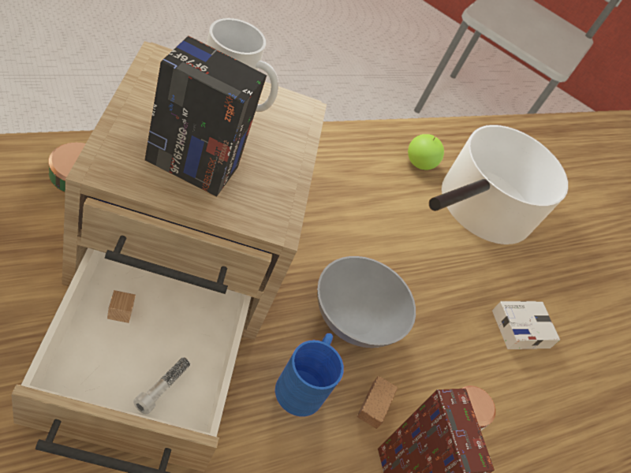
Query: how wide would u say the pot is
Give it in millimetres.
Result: 186mm
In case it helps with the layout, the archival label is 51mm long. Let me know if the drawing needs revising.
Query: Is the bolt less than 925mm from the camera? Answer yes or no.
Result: yes
